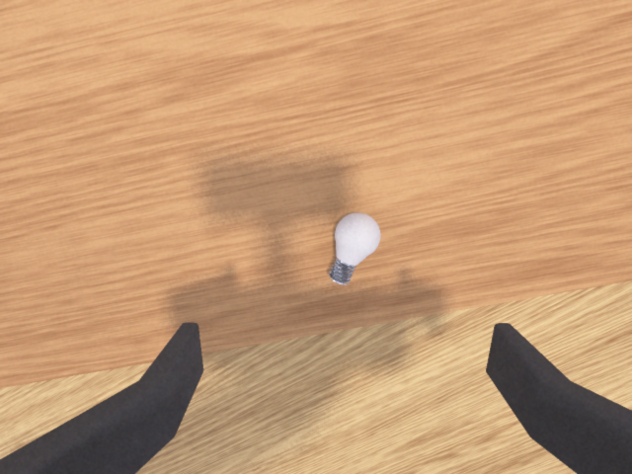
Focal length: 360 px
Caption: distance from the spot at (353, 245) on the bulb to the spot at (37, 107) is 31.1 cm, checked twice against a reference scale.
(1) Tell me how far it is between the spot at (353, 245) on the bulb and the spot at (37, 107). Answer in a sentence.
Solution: The segment joining the spot at (353, 245) on the bulb and the spot at (37, 107) has a length of 31.1 cm.
